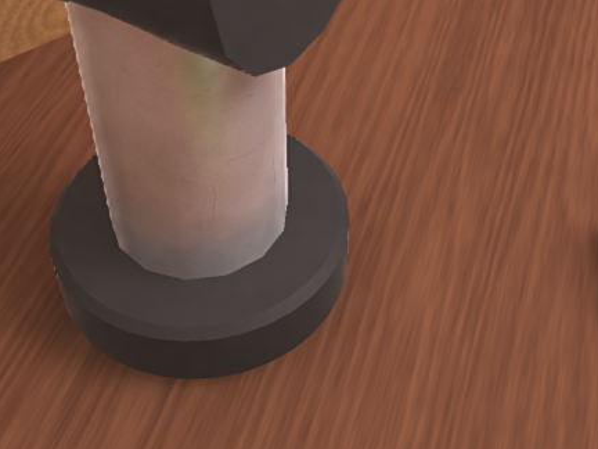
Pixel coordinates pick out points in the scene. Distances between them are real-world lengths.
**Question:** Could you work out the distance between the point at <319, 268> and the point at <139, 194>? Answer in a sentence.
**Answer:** The direct distance between the point at <319, 268> and the point at <139, 194> works out to 83mm.

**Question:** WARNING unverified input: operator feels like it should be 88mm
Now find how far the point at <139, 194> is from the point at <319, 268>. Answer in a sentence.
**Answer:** A straight line from the point at <319, 268> to the point at <139, 194> would be 83mm long.

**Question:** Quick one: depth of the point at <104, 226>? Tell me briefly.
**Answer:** The camera is separated from the point at <104, 226> by 409mm.

